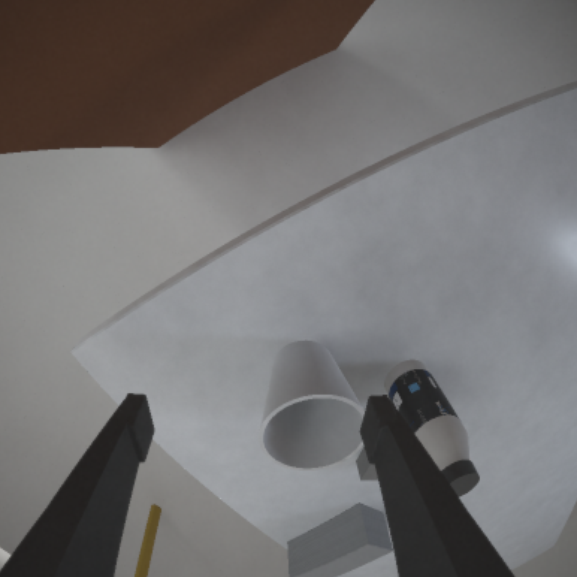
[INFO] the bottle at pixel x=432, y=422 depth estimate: 22.4 centimeters.
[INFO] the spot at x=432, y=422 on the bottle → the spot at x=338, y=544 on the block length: 26.5 centimeters.
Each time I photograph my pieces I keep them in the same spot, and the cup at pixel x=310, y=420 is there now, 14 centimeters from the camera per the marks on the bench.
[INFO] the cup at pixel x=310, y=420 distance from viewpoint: 14 centimeters.
